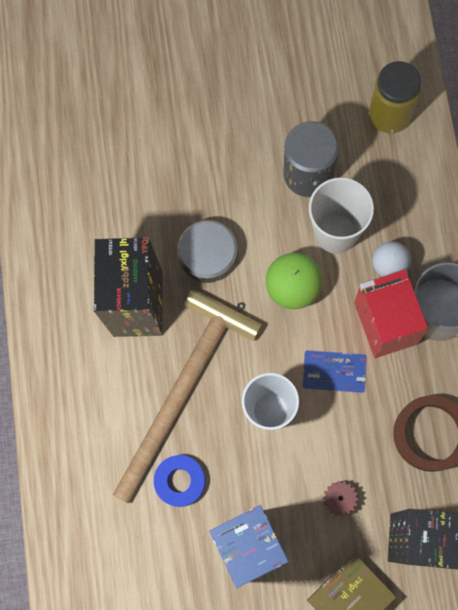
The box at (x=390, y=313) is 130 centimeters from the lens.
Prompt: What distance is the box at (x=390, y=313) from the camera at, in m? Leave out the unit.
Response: 1.3

